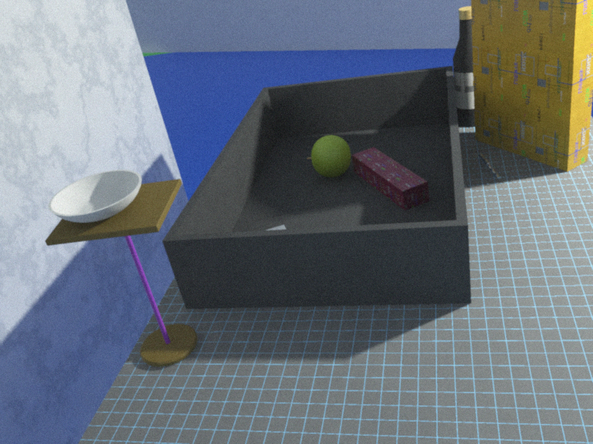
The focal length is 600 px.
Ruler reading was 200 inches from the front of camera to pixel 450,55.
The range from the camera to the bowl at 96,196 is 33 inches.
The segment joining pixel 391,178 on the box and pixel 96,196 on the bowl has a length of 23 inches.
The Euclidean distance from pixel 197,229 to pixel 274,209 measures 10 inches.
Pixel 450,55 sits 200 inches from the camera.
